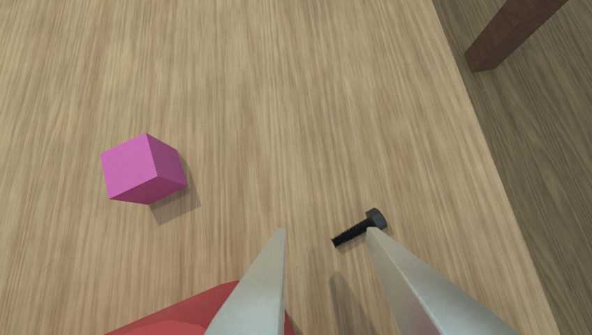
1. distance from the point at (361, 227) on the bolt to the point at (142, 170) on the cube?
Roughly 15.1 cm.
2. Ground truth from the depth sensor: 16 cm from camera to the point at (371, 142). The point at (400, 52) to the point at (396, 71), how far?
Roughly 1.8 cm.
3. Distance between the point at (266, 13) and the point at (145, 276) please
Roughly 23.3 cm.
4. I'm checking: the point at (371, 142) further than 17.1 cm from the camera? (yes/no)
No.
